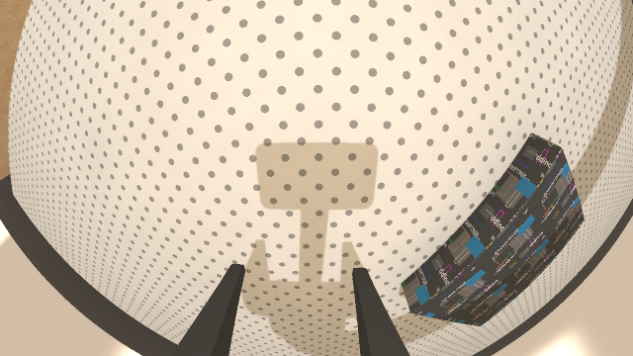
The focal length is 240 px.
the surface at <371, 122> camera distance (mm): 115
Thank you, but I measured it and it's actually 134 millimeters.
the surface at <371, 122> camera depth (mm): 134
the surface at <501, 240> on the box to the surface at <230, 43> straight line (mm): 222
